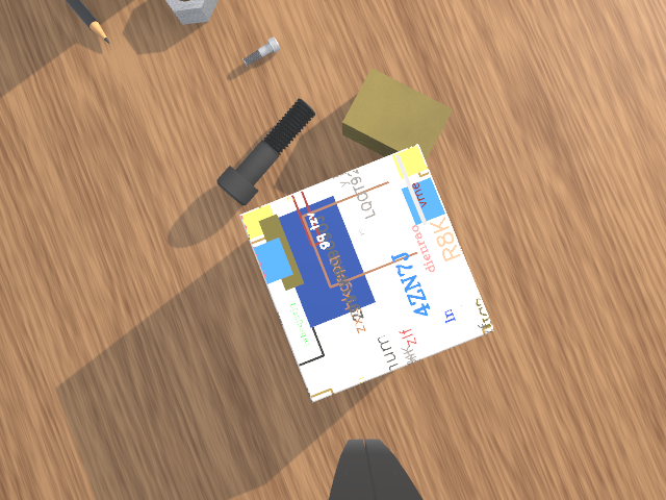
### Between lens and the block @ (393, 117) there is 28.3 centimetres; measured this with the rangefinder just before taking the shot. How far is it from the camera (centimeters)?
28.3 centimetres

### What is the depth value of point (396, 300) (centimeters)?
around 23.2 centimetres

